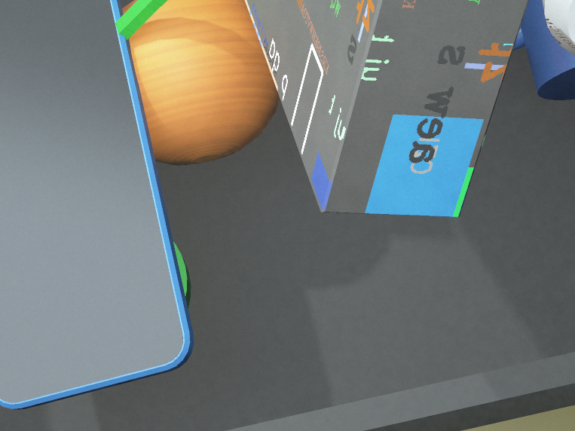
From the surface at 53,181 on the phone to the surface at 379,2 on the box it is 20.6 centimeters.
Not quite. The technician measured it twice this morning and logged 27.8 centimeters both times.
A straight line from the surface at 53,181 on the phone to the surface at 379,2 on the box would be 27.8 centimeters long.
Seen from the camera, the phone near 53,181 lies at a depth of 93.9 centimeters.
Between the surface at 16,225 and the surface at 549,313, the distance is 27.2 centimeters.
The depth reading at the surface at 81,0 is 94.8 centimeters.
